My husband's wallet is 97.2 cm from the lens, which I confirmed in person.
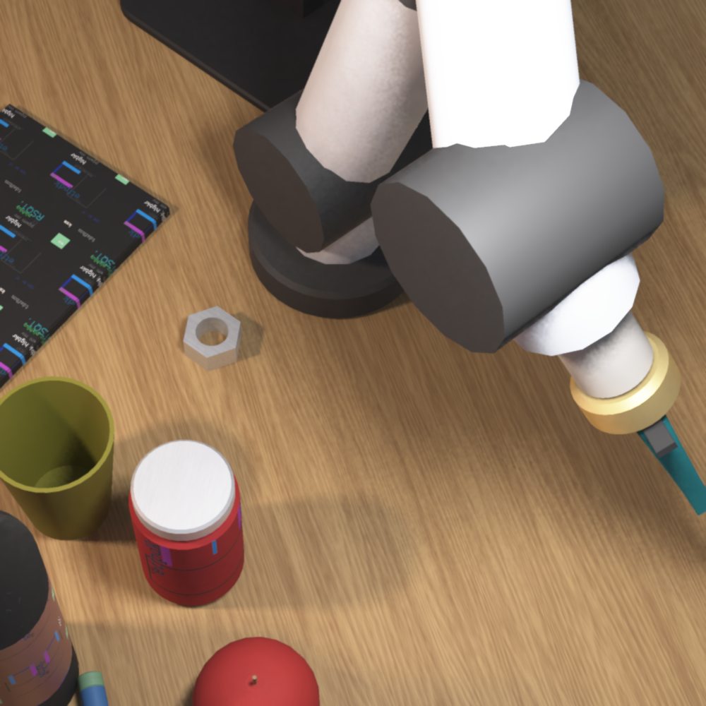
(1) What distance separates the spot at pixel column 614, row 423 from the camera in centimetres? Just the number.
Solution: 90.9
